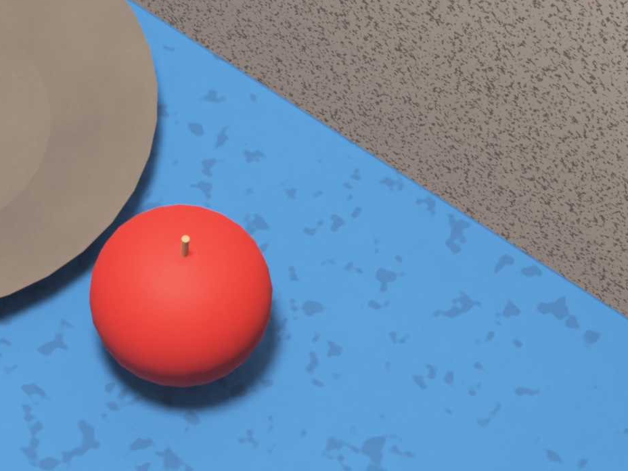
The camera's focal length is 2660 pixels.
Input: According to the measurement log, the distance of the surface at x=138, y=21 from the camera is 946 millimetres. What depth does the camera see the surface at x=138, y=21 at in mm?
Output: 946 millimetres
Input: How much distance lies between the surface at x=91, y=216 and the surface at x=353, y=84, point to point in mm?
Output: 380 millimetres
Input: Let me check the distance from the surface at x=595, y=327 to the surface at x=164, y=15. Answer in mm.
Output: 466 millimetres
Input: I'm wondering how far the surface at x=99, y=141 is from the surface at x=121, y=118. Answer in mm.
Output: 11 millimetres
